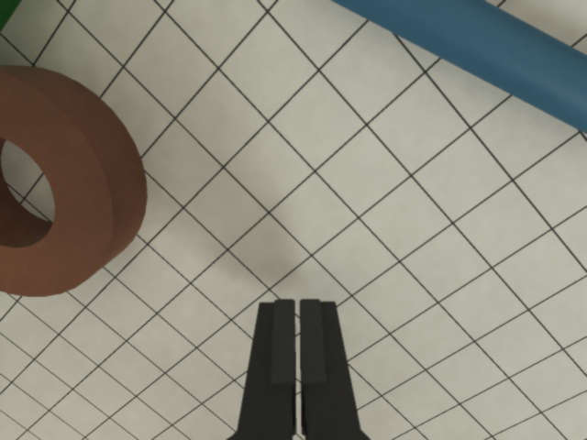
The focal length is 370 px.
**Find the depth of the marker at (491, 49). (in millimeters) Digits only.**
80

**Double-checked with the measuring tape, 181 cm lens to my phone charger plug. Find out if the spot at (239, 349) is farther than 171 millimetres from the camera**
No

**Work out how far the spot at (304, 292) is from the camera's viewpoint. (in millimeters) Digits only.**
122

